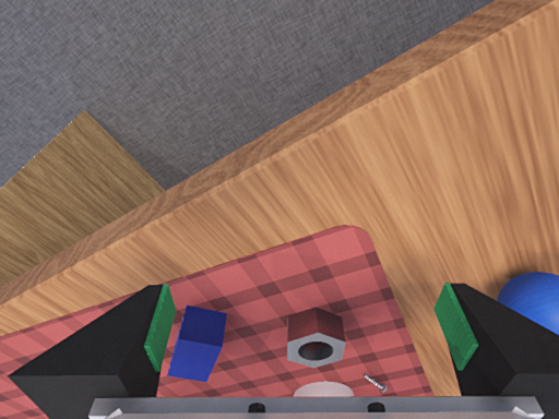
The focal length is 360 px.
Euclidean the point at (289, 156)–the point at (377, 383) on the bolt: 192 mm
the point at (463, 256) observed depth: 184 mm
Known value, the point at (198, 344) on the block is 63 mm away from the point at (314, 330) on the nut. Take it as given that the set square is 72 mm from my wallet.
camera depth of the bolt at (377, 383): 255 mm
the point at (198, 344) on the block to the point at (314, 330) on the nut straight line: 63 mm
